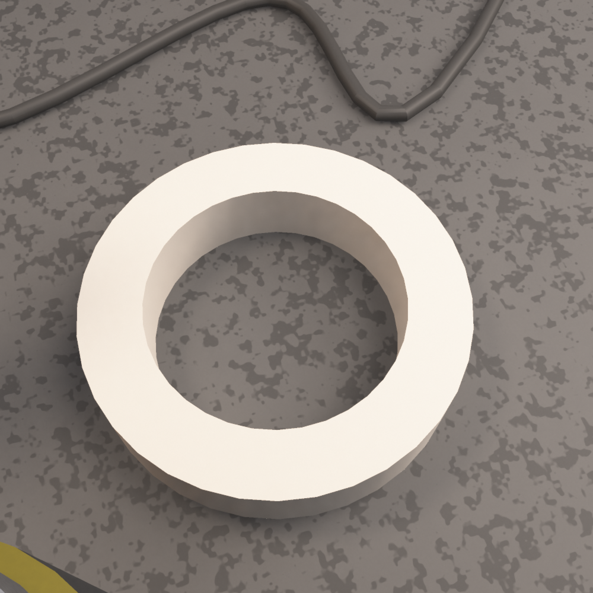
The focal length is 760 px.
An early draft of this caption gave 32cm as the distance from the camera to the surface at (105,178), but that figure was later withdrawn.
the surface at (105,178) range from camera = 26.6cm.
